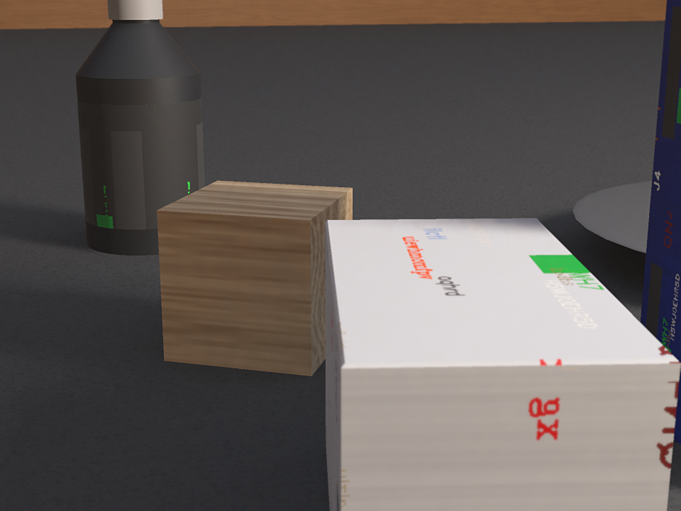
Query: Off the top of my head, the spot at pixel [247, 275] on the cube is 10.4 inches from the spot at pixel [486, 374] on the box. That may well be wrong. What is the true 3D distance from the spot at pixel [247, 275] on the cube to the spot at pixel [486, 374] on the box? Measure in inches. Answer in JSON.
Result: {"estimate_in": 8}
